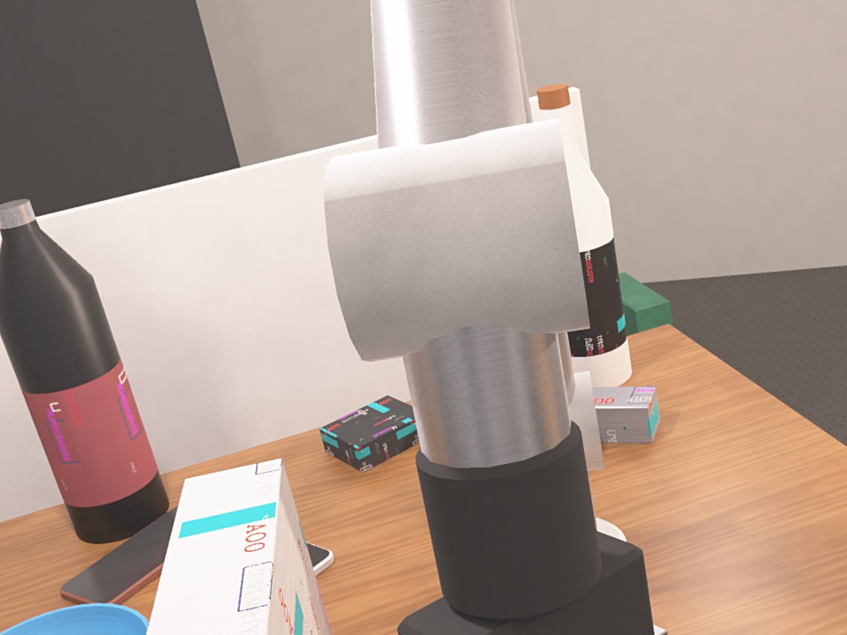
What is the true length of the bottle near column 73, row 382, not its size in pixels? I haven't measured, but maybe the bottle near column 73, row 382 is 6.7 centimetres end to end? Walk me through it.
Depth: about 95.8 cm
Edges: (7, 202), (133, 535)
Apparent size = sqrt((133 - 7)^2 + (535 - 202)^2) = 356 px
Focal length: about 1100 px
Real size = depth * apparent size / focal length = 95.8 * 356 / 1100 = 31.0 cm
